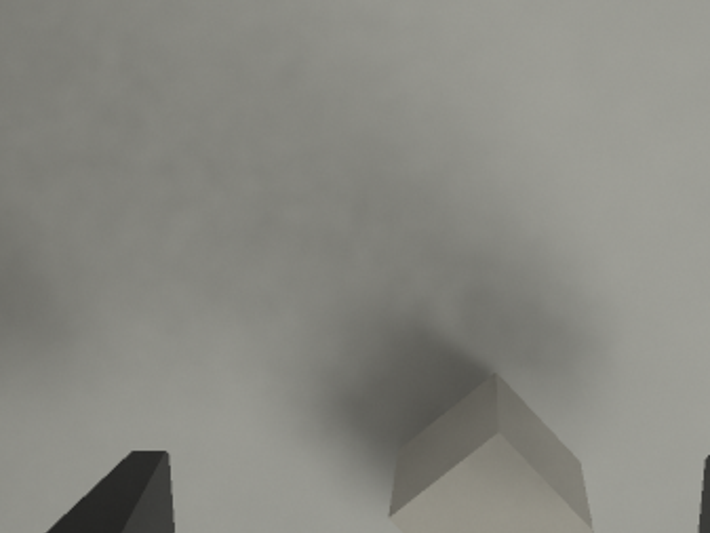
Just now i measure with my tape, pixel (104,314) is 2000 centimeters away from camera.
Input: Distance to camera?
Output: I think there's been a mix-up: it looks like 17 centimeters, not 2000 centimeters.
